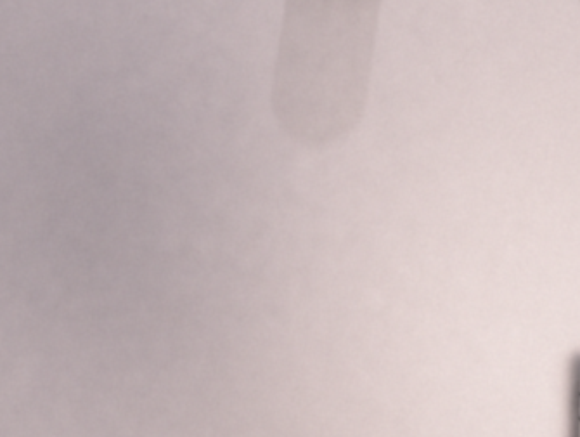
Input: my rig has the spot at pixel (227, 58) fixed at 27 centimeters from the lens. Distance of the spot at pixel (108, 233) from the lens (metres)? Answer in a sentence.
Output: It's 0.277 meters away.
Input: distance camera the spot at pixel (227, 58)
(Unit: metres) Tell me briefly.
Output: 0.27 meters, going by the figure you gave.
